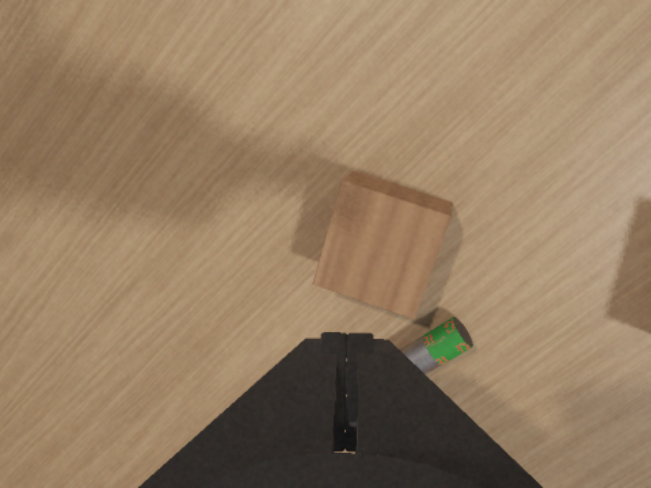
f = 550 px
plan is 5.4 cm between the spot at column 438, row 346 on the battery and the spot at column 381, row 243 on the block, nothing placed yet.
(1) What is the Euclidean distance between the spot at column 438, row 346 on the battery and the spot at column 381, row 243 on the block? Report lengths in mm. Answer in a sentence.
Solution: Going straight from the spot at column 438, row 346 on the battery to the spot at column 381, row 243 on the block covers 50 mm.
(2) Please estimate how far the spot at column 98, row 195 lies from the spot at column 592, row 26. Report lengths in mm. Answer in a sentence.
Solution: Taking depth into account, the spot at column 98, row 195 and the spot at column 592, row 26 are 211 mm apart.
